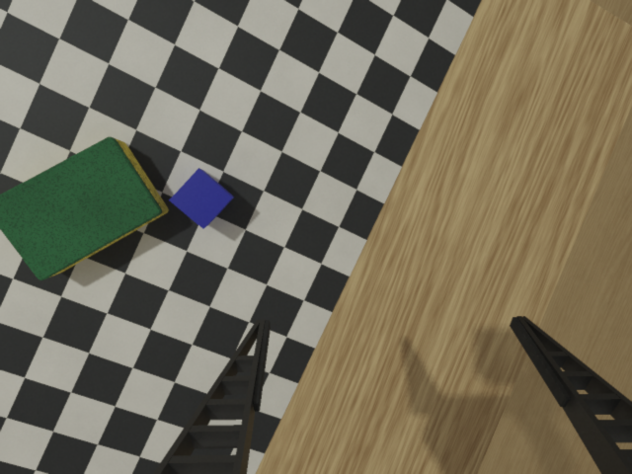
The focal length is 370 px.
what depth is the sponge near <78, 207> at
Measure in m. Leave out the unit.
0.242
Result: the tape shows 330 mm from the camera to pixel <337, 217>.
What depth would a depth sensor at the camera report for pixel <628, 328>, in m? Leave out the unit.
1.329
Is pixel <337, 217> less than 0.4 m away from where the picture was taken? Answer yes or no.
Yes
